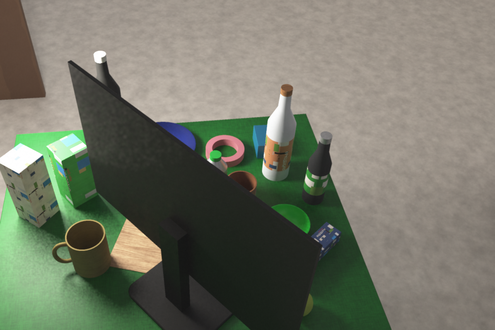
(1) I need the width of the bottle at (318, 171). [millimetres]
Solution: approximately 58mm
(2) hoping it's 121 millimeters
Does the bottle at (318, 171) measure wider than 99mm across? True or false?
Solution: false
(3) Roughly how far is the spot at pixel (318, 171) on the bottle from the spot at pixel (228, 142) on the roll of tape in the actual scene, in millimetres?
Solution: approximately 341mm
